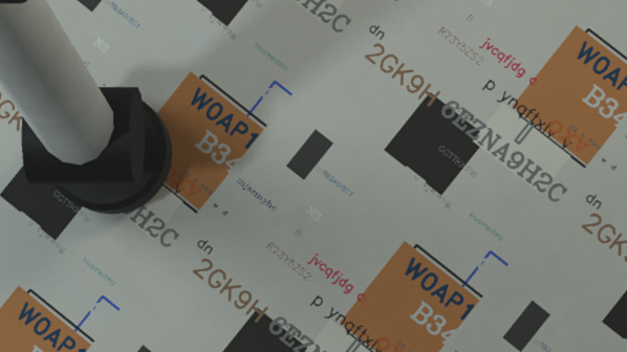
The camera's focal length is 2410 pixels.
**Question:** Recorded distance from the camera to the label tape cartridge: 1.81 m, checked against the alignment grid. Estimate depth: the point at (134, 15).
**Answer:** 1.61 m

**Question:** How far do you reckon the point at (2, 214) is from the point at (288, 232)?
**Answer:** 0.19 m

